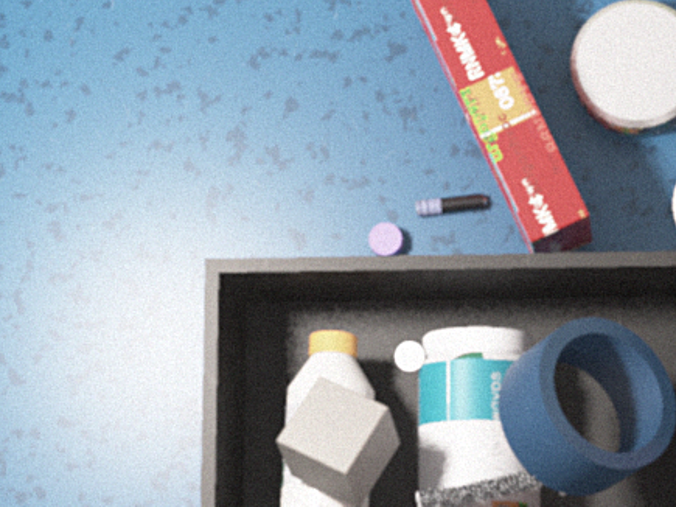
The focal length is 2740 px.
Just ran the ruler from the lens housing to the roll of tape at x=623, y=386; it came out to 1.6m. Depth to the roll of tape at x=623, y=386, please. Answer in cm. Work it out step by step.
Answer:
Distance from the camera ≈ 160.0 cm (as stated)
There's nothing to calculate: the depth is 160.0 cm.
